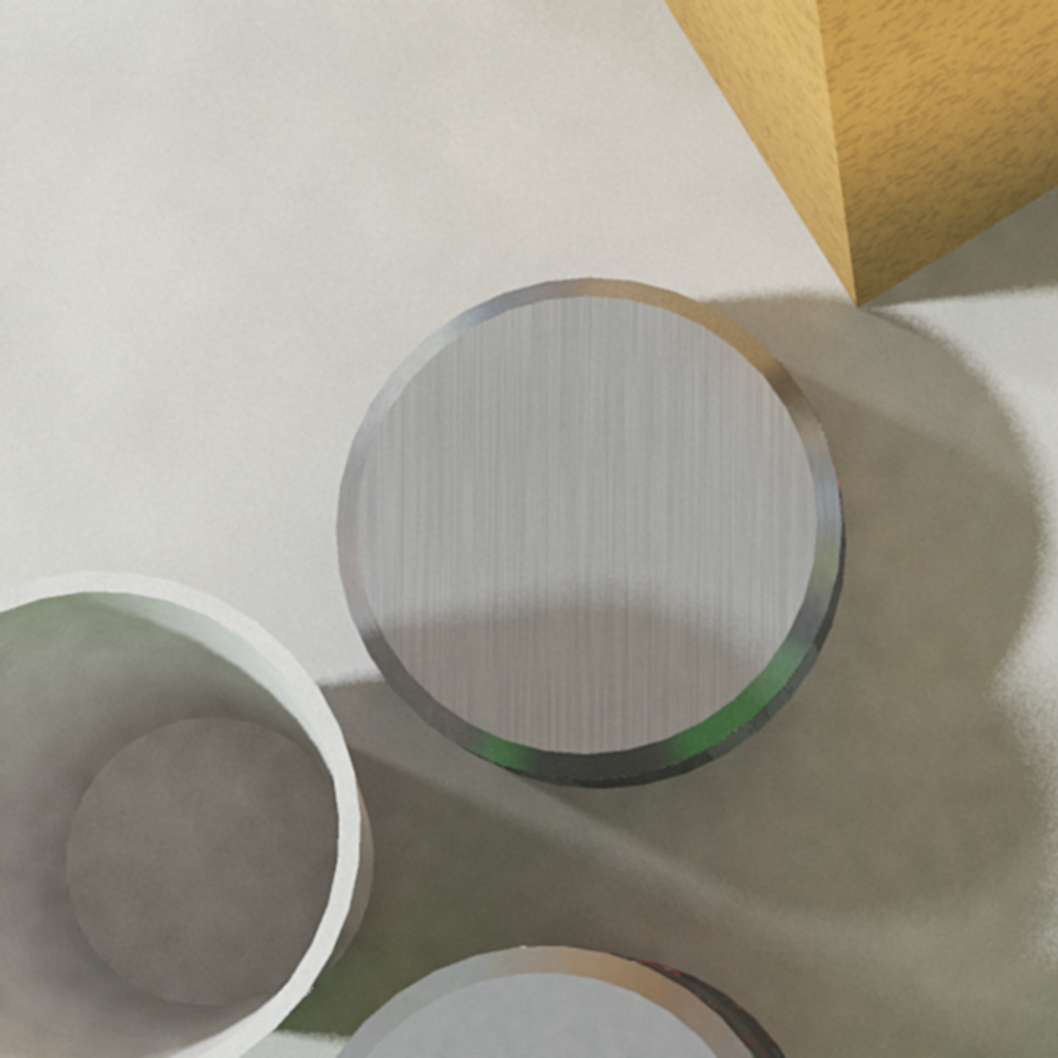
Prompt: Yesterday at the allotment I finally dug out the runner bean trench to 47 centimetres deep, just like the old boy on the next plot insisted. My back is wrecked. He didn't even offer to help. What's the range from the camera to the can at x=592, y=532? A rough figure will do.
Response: 67 centimetres

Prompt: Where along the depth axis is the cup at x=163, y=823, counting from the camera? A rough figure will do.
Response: 69 centimetres

